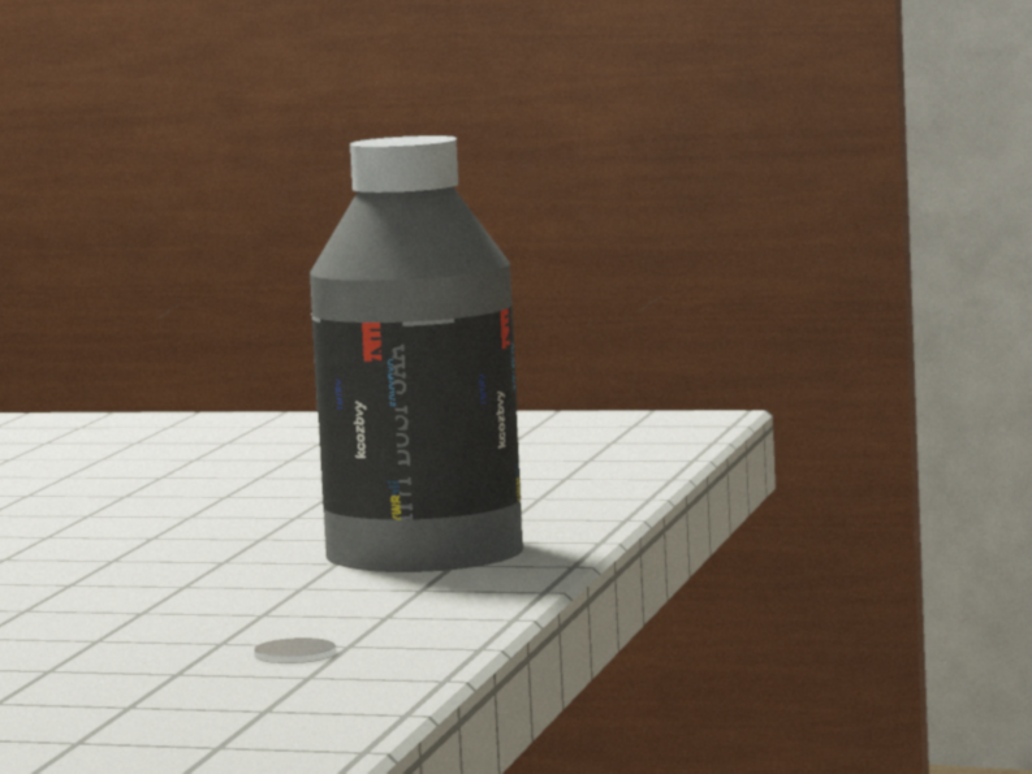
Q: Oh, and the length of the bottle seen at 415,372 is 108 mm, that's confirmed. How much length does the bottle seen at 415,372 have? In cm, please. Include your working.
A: Physical span = 10.8 cm (given)
So the length is 10.8 cm.
